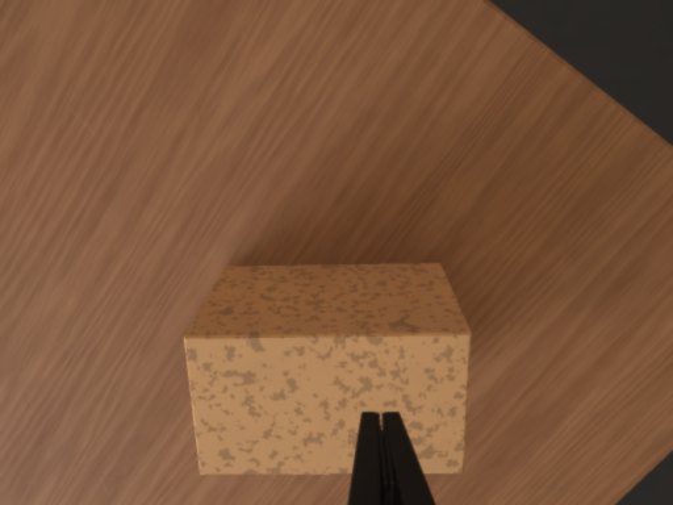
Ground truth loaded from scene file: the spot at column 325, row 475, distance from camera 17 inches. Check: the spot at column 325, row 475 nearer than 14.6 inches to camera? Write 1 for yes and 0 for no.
0
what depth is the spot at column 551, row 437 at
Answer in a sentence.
Seen from the camera, the spot at column 551, row 437 lies at a depth of 16.4 inches.
